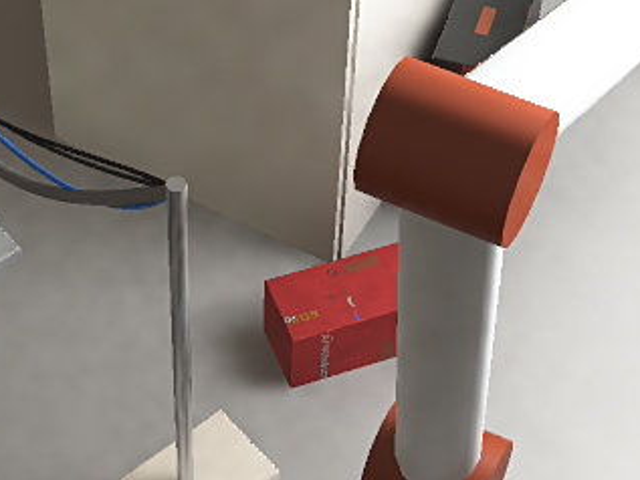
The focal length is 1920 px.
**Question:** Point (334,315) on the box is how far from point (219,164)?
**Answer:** approx. 18.5 centimeters

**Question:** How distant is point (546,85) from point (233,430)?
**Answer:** approx. 58.2 centimeters

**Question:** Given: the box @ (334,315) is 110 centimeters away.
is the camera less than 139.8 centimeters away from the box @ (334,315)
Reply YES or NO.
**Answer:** YES

